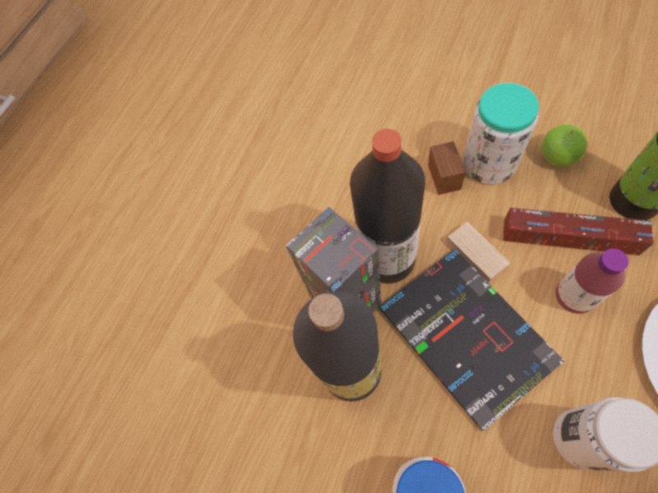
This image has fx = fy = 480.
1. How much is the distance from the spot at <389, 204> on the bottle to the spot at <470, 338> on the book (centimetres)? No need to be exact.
roughly 28 centimeters
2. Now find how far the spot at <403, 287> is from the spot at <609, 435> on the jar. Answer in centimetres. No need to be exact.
roughly 32 centimeters
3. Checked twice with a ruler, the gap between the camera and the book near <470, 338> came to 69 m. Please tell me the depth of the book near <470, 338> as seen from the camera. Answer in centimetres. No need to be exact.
69 m can't be right. It looks like about 69 centimeters.
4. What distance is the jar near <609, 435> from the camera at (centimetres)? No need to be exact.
roughly 50 centimeters
